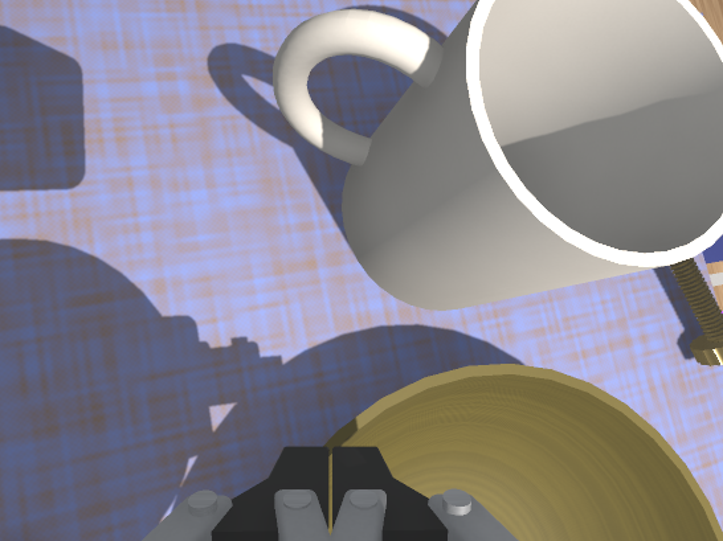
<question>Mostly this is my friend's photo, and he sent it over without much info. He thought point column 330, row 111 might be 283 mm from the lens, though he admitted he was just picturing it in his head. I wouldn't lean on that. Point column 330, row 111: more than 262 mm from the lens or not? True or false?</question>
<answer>False</answer>
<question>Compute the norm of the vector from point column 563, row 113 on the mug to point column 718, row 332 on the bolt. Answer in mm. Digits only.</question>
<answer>121</answer>
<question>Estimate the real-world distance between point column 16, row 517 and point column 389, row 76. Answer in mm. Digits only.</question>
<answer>196</answer>
